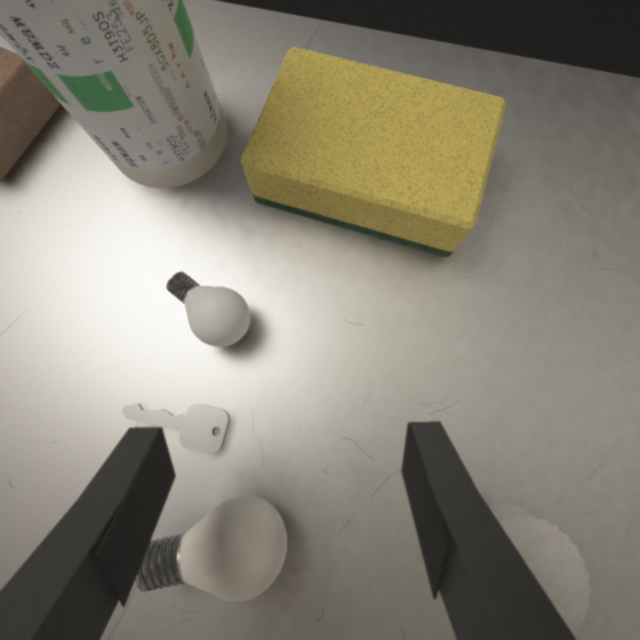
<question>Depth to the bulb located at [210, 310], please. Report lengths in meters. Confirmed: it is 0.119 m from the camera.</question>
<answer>0.119 m</answer>
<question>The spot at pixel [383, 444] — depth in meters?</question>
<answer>0.128 m</answer>
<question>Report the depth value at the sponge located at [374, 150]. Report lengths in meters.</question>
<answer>0.126 m</answer>
